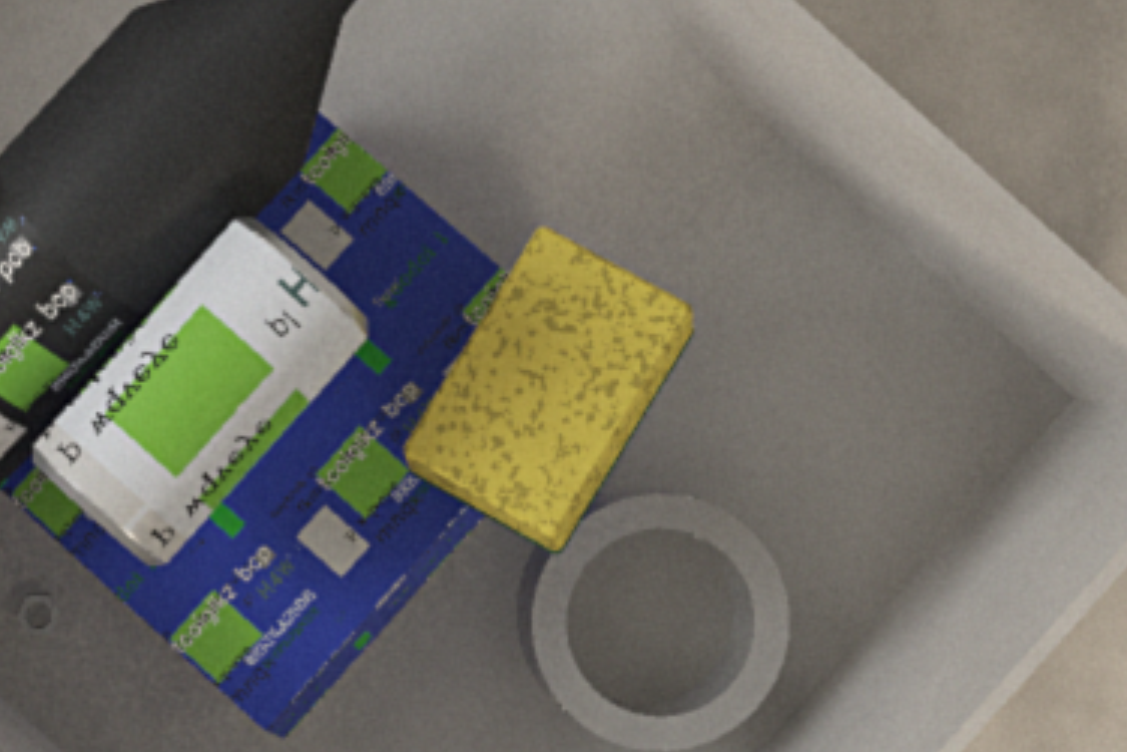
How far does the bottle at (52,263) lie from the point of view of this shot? 1.51 metres.
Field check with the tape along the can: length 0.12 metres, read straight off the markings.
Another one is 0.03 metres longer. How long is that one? 0.15 metres.
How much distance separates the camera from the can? 1.47 metres.
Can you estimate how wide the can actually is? 0.06 metres.
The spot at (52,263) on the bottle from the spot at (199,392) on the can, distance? 0.08 metres.
